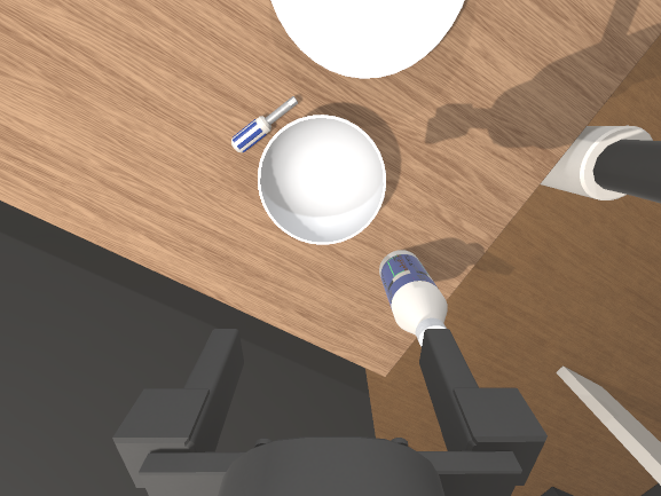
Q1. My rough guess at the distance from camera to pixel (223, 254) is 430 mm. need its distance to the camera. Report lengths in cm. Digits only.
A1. 44

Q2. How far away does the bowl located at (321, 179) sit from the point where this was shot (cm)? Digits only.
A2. 39.9

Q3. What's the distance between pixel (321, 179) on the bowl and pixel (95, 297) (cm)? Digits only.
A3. 35.4

